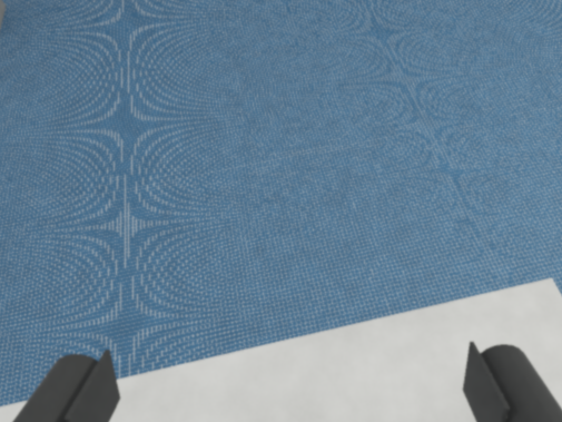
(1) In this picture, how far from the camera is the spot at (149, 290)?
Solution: 57.7 inches
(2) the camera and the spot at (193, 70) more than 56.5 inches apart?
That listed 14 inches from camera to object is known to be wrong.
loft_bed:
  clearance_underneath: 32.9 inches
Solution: Yes
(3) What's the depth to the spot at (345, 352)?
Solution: 15.3 inches
